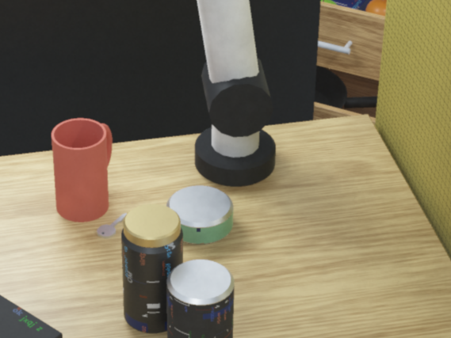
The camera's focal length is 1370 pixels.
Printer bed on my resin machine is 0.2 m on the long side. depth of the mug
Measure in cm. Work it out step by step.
Real size ~ 13.2 cm
Opposite edges: (82, 119), (82, 222)
Apparent size = 222 - 119 = 103 px
Distance from the camera = focal length * real size / apparent size = 1370 * 13.2 / 103 = 175.6 cm
